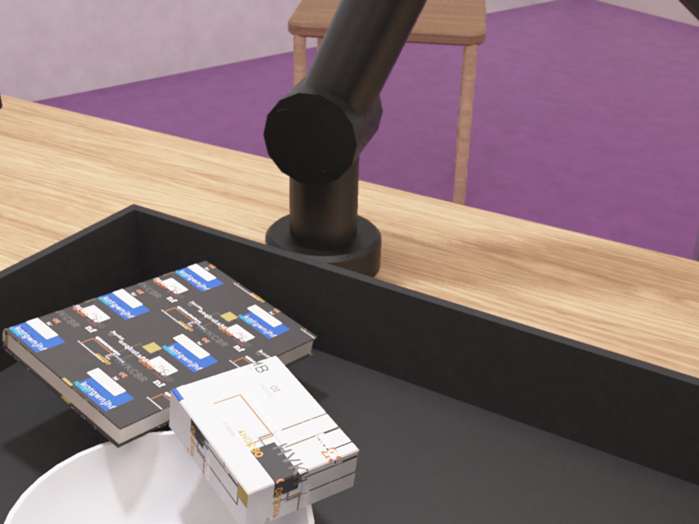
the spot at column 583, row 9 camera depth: 429.8 centimetres
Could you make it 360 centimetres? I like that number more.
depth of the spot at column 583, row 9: 429.8 centimetres
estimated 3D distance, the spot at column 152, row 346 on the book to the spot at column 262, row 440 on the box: 14.1 centimetres
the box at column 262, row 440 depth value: 54.8 centimetres
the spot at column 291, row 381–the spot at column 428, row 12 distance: 186.8 centimetres
